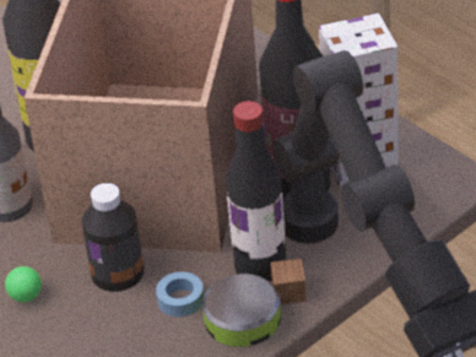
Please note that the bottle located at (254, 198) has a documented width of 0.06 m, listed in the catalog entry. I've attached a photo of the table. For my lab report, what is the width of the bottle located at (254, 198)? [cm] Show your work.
Real size: about 6.0 cm (your figure)
So the width is 6.0 cm.
